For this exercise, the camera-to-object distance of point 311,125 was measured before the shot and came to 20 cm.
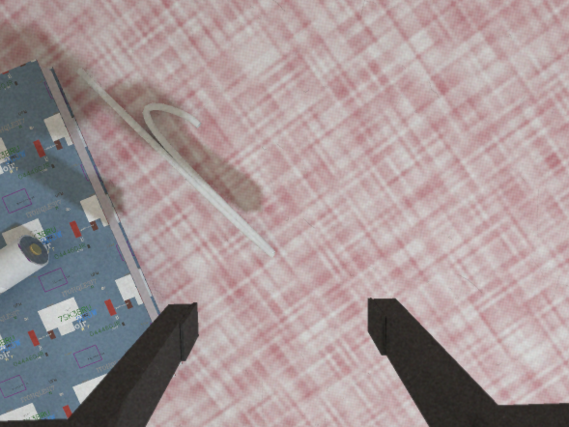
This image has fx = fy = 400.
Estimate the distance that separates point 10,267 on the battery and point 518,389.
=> Straight line: 25.7 cm.
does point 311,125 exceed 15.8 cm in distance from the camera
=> yep
